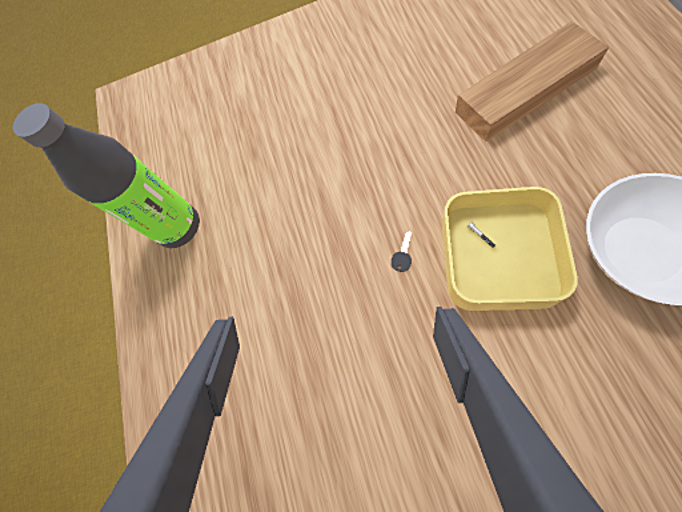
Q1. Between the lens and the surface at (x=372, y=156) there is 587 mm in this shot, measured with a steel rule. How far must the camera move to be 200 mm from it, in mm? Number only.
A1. 387

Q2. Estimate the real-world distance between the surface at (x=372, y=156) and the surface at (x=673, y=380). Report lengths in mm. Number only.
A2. 470

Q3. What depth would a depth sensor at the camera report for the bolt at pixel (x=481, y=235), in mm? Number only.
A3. 502

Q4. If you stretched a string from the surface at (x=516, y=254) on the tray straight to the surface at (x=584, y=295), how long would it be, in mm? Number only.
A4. 93

